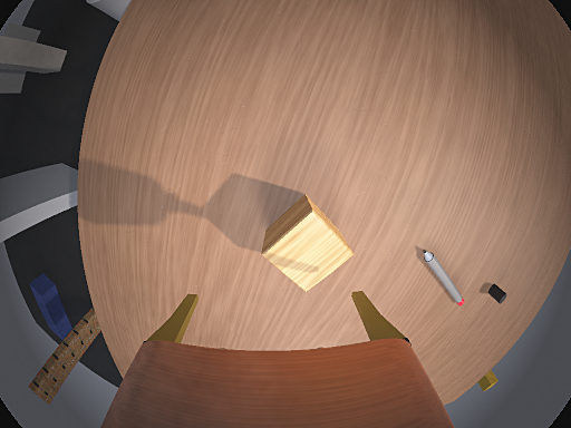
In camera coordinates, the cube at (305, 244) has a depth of 12 cm.
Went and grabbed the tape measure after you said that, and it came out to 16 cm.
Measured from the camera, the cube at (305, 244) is 16 cm away.
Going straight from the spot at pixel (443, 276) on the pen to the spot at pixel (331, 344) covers 19 cm.
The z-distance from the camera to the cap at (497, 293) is 24 cm.
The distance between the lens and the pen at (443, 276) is 22 cm.
